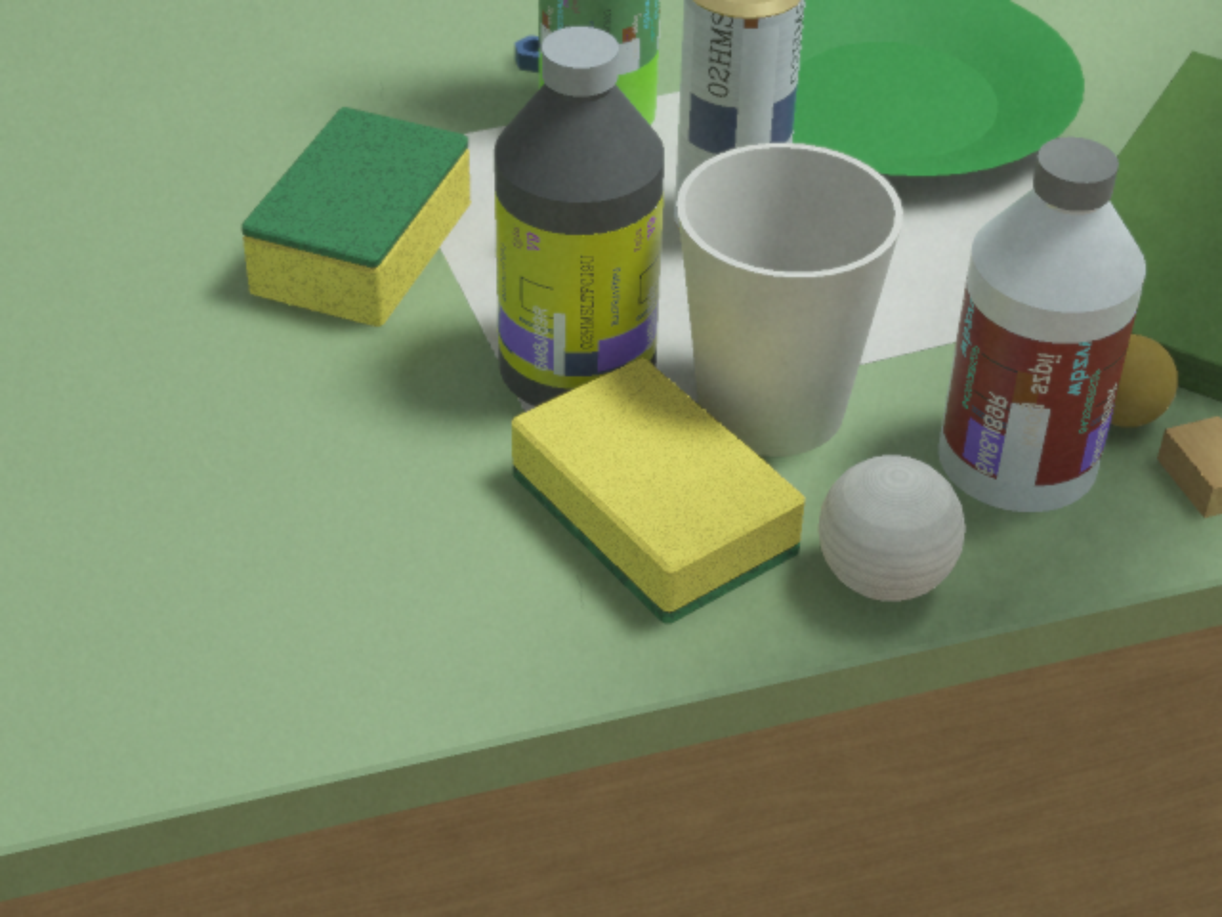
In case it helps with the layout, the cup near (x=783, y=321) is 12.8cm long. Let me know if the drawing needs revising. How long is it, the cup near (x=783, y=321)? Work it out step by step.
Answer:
Real size = 12.8 cm (given)
Answer: 12.8 cm
